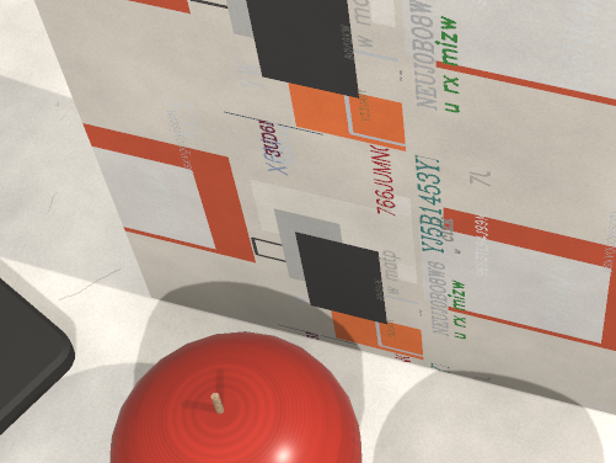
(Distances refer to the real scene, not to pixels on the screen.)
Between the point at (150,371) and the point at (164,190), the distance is 6 centimeters.
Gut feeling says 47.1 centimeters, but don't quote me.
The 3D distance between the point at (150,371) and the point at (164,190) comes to 6 centimeters.
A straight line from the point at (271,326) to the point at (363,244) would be 9.2 centimeters long.
